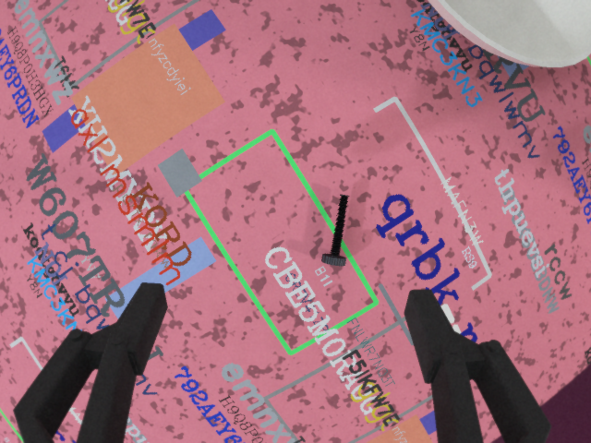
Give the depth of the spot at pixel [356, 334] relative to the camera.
The camera is separated from the spot at pixel [356, 334] by 201 millimetres.

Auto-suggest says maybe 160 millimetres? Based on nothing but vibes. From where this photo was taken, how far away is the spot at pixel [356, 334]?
The distance from the camera to the spot at pixel [356, 334] is 201 millimetres.

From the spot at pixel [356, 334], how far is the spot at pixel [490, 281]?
Between the spot at pixel [356, 334] and the spot at pixel [490, 281], the distance is 81 millimetres.

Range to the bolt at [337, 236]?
The range from the camera to the bolt at [337, 236] is 188 millimetres.

